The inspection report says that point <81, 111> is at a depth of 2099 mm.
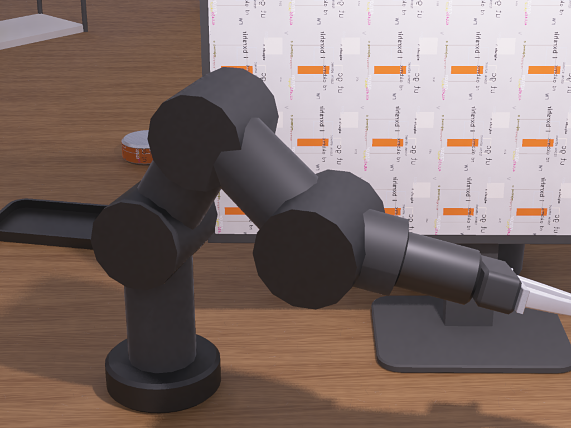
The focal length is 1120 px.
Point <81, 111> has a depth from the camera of 2099 mm.
